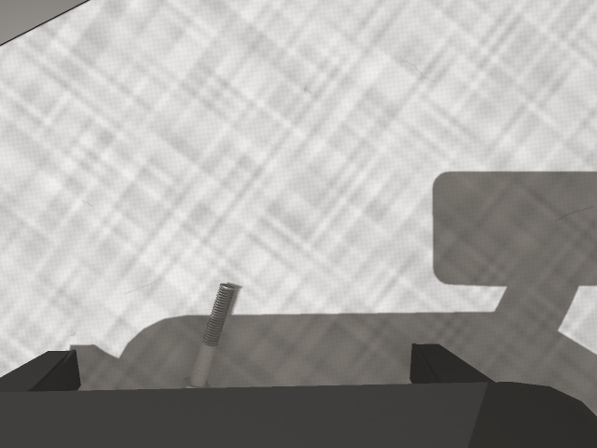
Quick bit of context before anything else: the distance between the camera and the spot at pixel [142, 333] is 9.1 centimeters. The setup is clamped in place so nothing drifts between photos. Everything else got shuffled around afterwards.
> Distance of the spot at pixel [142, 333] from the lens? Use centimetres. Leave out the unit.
9.1
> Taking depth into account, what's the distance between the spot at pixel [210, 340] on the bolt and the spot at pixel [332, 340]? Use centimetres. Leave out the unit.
2.4
